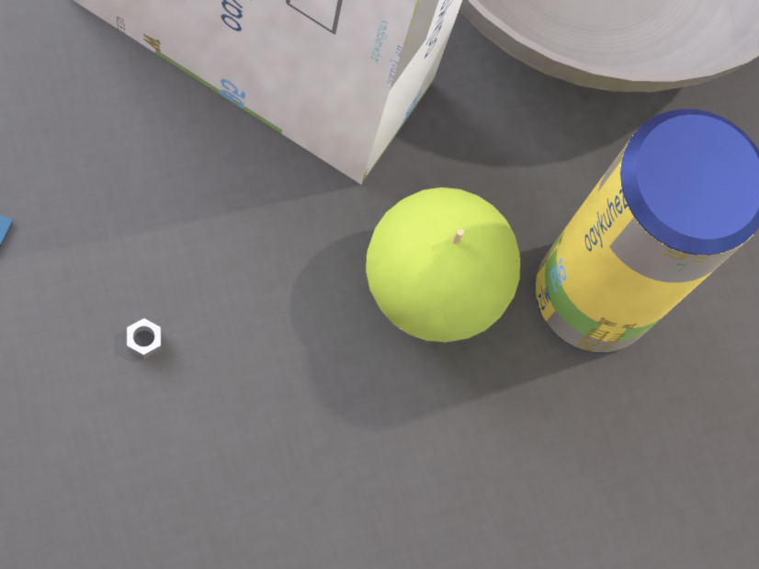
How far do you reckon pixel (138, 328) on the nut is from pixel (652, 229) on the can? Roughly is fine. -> A straight line from pixel (138, 328) on the nut to pixel (652, 229) on the can would be 8 inches long.
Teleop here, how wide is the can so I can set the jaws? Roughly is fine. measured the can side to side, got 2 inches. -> The can has a width of 2 inches.
